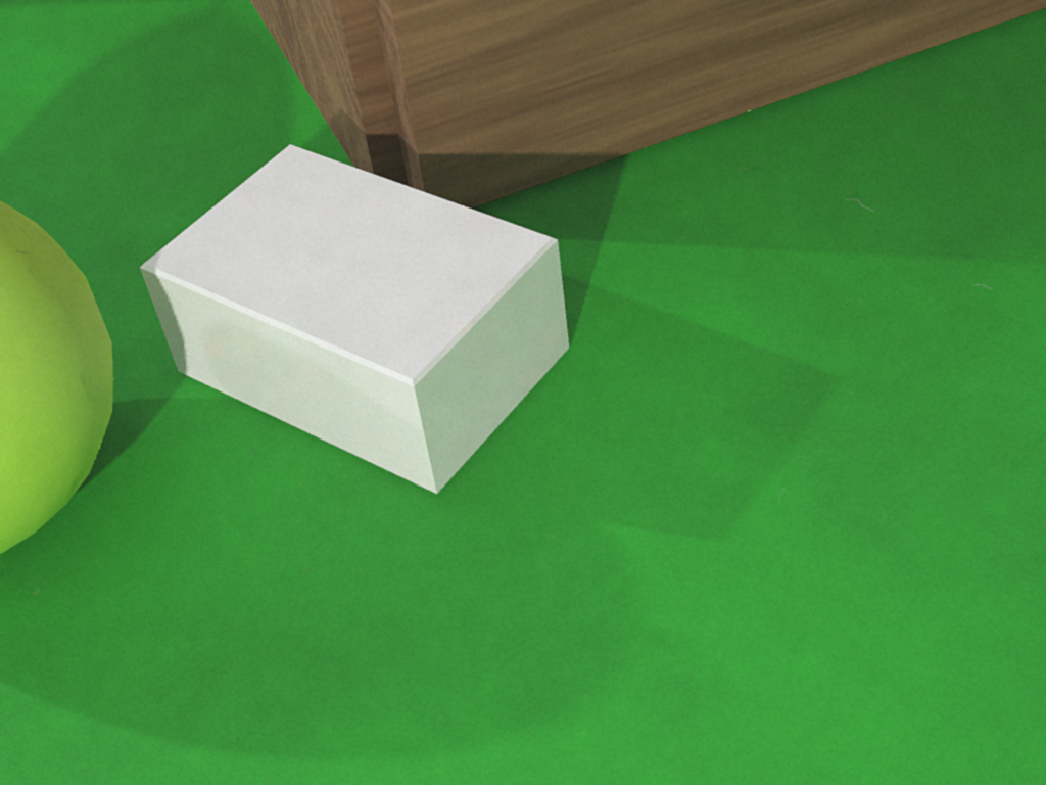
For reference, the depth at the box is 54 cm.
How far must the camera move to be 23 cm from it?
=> 31 cm
